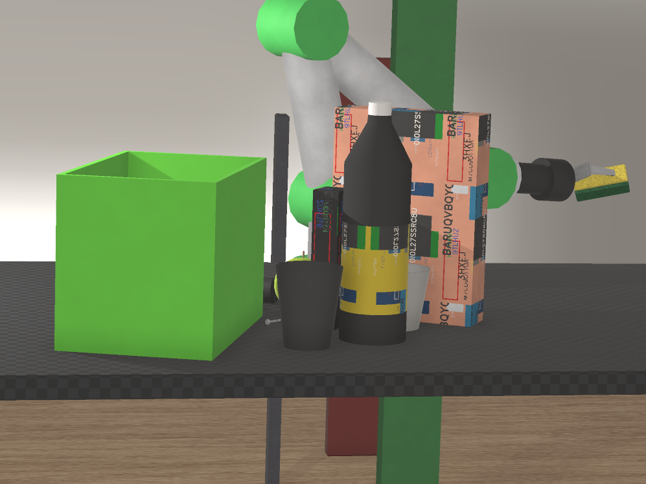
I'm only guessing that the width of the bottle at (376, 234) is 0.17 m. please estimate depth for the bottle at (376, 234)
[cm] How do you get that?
Real size ≈ 8.7 cm
Endpoints: (342, 222), (409, 224)
Apparent size = √((409 - 342)² + (224 - 222)²) = 67 px
Focal length ≈ 1890 px
Depth = focal length × real size / apparent size = 1890 × 8.7 / 67 = 245.4 cm
